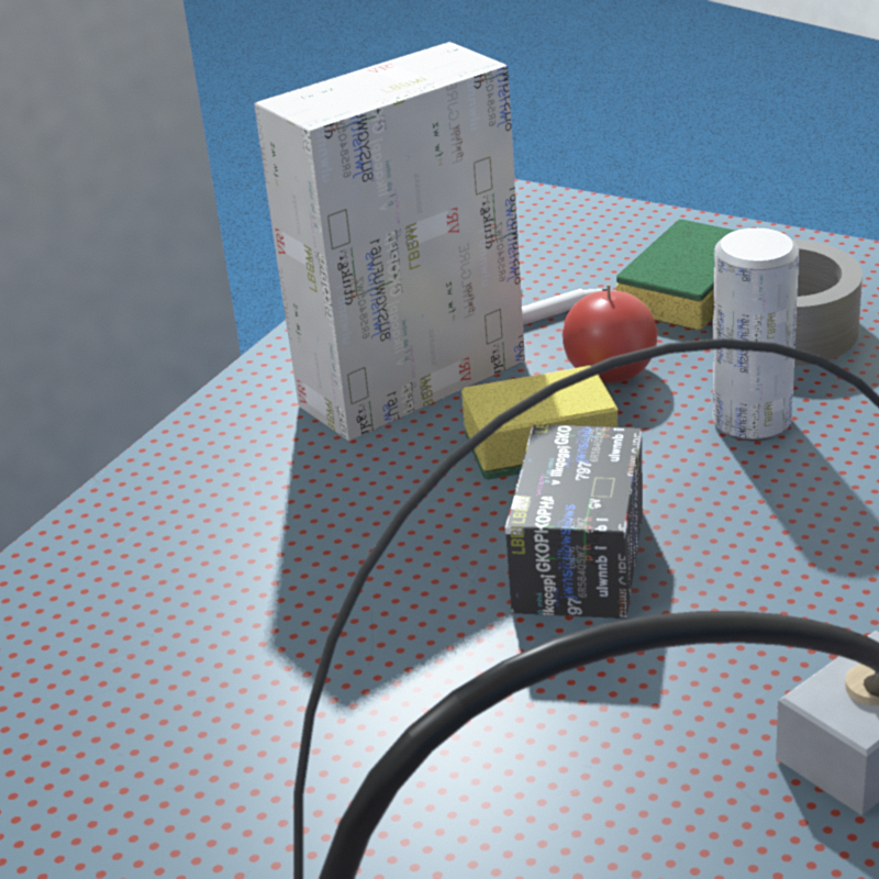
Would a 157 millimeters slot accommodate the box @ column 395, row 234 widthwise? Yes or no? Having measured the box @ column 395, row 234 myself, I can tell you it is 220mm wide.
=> No
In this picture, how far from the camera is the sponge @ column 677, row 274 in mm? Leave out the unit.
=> 1693
